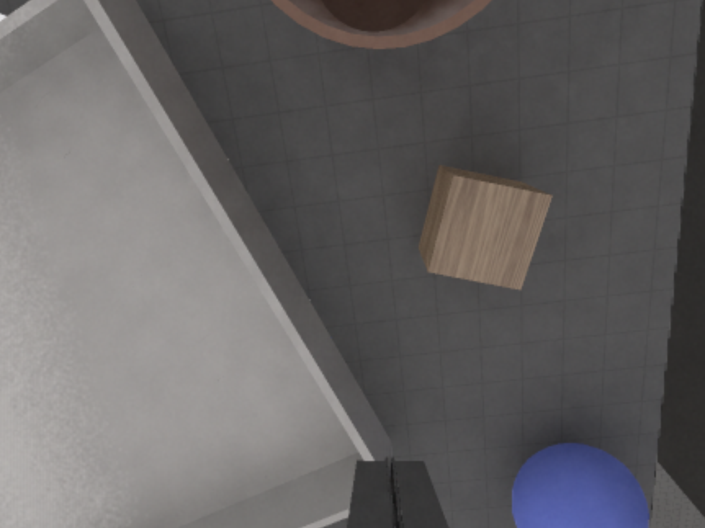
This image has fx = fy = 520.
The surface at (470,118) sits 24.9 centimetres from the camera.
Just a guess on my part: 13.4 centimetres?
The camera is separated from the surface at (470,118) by 24.9 centimetres.
